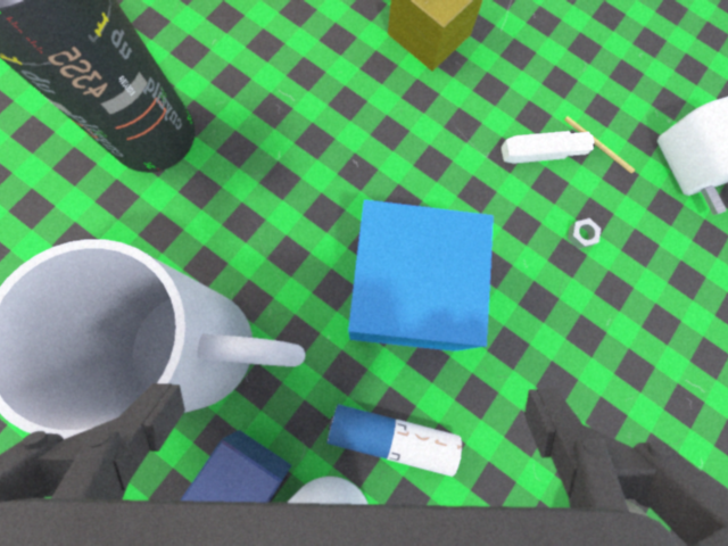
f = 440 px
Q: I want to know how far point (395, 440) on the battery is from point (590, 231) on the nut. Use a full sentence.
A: The straight-line distance between point (395, 440) on the battery and point (590, 231) on the nut is 178 millimeters.
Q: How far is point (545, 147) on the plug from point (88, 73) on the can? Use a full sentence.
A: Measured point to point, point (545, 147) on the plug and point (88, 73) on the can are 247 millimeters apart.
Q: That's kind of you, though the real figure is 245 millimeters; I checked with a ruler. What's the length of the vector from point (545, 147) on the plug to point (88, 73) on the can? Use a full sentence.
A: In the real scene, point (545, 147) on the plug and point (88, 73) on the can are separated by 245 millimeters, point to point.
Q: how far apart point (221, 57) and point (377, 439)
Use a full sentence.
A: Taking depth into account, point (221, 57) and point (377, 439) are 261 millimeters apart.
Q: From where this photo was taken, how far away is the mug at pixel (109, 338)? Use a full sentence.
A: The depth at the mug at pixel (109, 338) is 228 millimeters.
